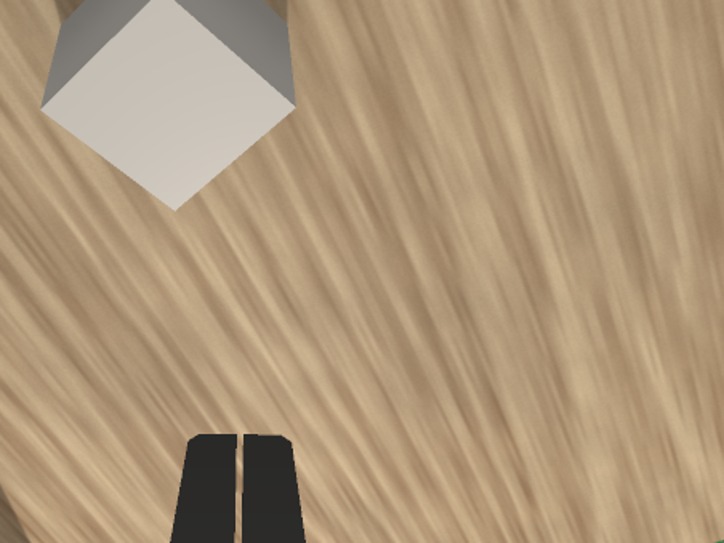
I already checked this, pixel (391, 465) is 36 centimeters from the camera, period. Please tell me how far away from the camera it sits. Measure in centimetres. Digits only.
36
